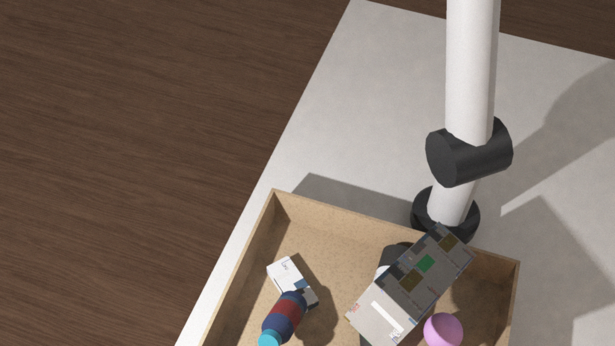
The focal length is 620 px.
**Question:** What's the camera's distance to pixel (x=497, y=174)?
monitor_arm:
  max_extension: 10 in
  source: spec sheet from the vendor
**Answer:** 44.6 in

